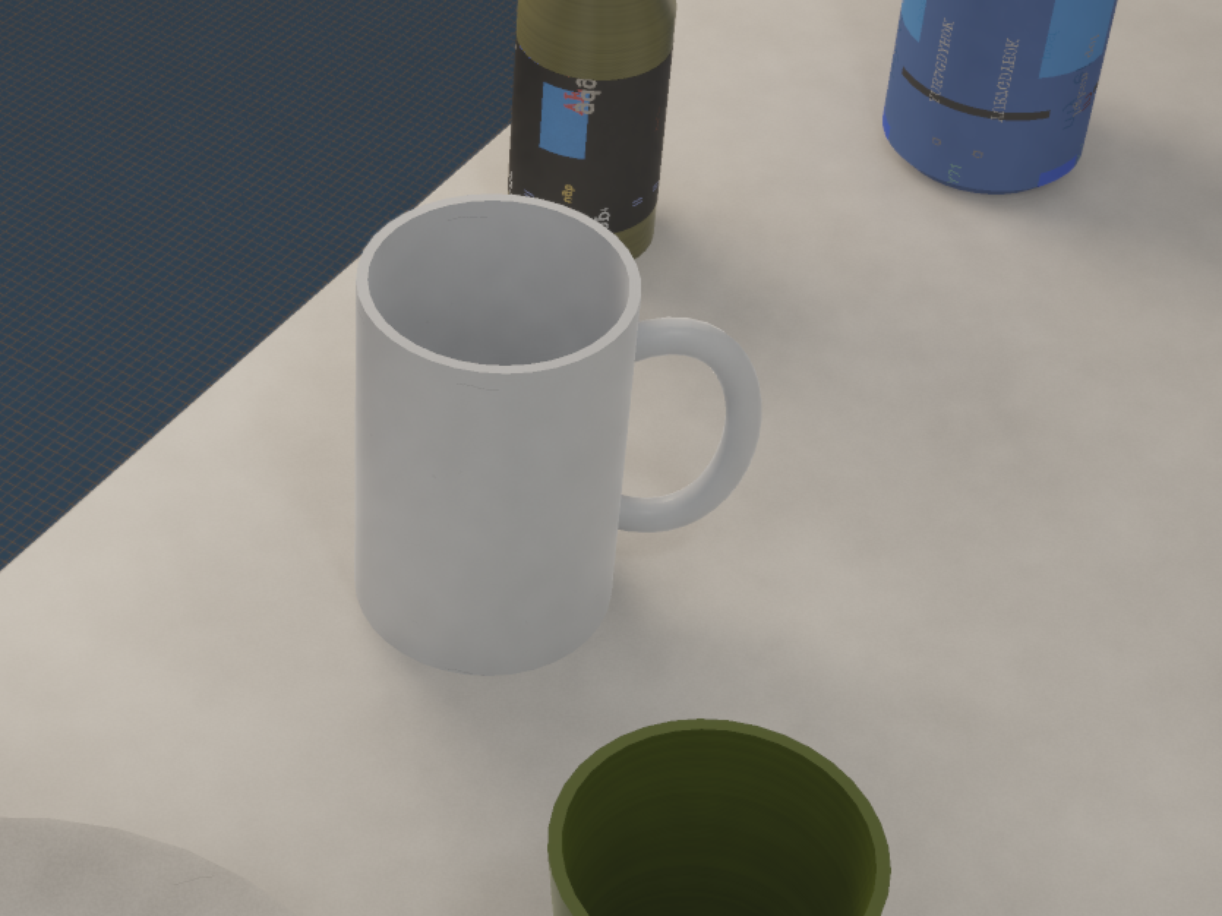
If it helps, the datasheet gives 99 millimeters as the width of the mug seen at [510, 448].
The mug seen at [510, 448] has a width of 99 millimeters.
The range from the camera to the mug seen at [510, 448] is 579 millimeters.
